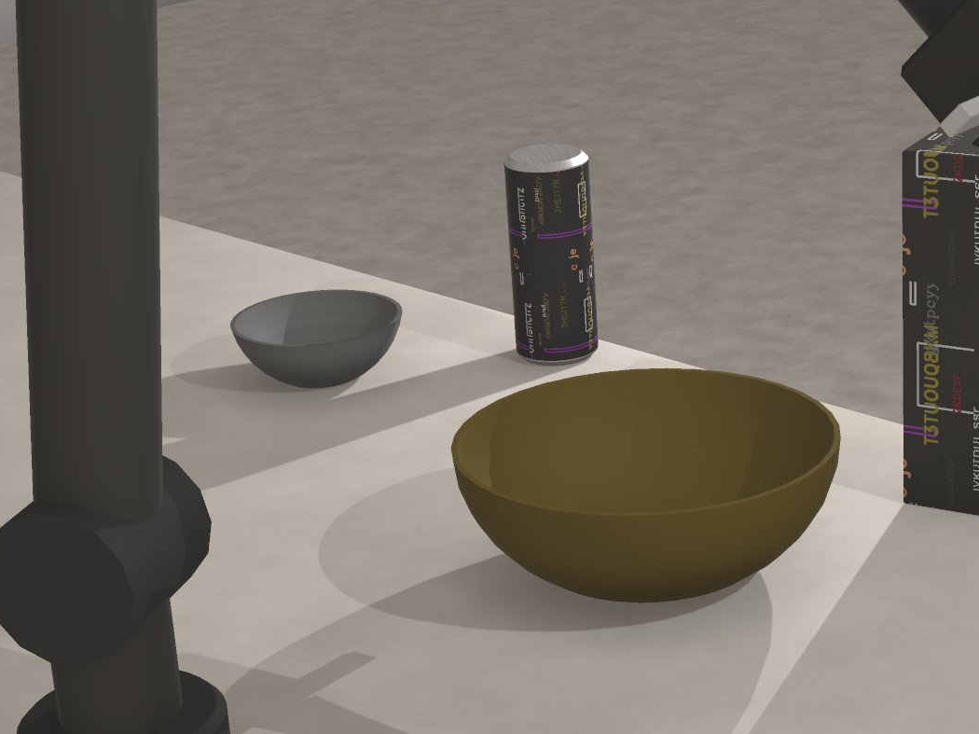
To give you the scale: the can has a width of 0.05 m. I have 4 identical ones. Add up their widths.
0.2 m
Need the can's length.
0.13 m
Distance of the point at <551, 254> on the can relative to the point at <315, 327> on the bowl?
0.17 m
